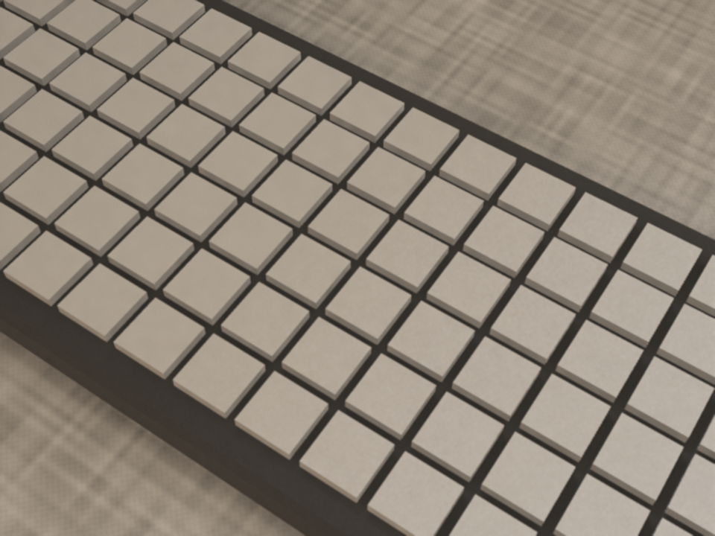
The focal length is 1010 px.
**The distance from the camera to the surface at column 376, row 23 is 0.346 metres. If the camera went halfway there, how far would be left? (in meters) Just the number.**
0.173

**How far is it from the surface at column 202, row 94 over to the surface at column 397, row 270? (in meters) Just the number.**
0.085

